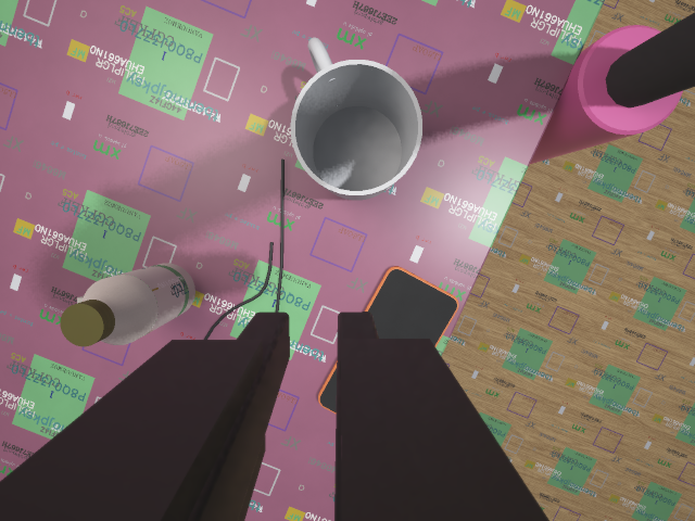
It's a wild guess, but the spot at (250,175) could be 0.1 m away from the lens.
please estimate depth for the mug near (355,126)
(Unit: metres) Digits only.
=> 0.369
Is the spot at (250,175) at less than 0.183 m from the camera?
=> no
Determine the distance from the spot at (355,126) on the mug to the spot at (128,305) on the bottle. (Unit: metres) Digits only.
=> 0.24
